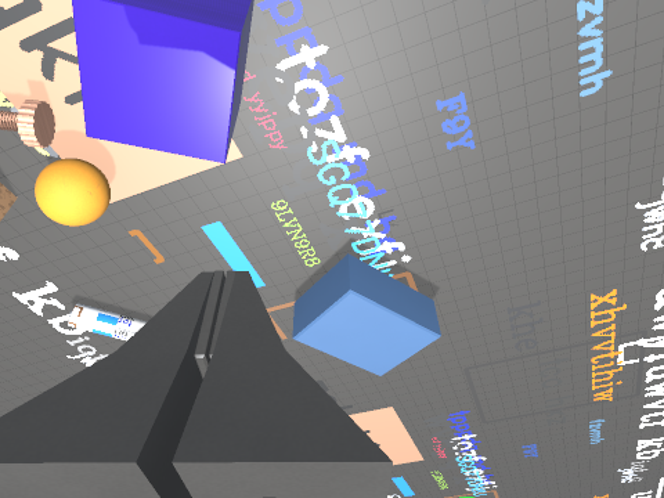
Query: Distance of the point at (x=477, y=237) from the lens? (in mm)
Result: 266 mm.
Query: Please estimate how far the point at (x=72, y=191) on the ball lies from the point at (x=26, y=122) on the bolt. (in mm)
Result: 31 mm.
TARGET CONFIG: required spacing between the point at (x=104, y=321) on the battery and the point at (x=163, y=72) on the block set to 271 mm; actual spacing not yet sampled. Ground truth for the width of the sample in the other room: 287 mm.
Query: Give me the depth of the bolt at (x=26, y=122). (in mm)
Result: 195 mm.
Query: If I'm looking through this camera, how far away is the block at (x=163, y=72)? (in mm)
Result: 151 mm.
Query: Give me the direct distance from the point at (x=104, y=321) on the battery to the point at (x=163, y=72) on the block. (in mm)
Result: 193 mm.
